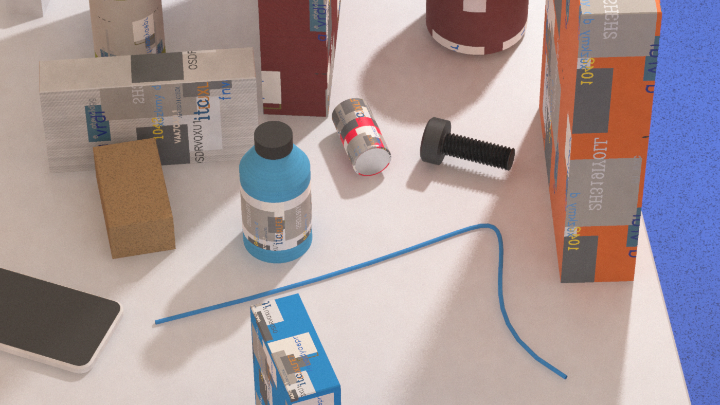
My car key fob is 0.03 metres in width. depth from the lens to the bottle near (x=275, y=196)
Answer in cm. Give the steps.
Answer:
True size ≈ 5.5 cm
Edge pixels: (240, 193), (311, 190)
Size in pixels = √((311 - 240)² + (193 - 190)²) = 71 px
Focal length ≈ 2530 px
Distance from the camera = focal length · true size / size in pixels = 2530 · 5.5 / 71 = 196.0 cm
